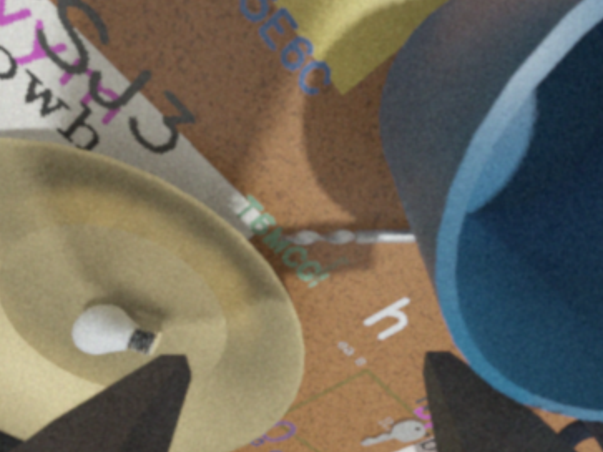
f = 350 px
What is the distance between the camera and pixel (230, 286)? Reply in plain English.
Pixel (230, 286) sits about 172 mm away.
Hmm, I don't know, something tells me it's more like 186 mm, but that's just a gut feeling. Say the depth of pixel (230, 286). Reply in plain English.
Estimated at 172 mm.
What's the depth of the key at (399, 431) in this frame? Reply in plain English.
About 224 mm from the camera.
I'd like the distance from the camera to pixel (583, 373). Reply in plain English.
It's 73 mm away.
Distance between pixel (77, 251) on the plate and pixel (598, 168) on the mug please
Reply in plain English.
Roughly 226 mm in a straight line.
